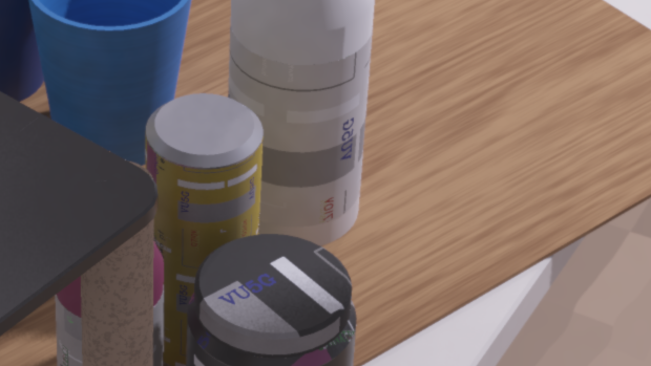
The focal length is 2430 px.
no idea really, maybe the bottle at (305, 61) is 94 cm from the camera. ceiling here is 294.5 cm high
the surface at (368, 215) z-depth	125.9 cm.
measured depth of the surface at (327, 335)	105.5 cm.
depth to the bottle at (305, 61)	116 cm.
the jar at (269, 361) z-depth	105.3 cm.
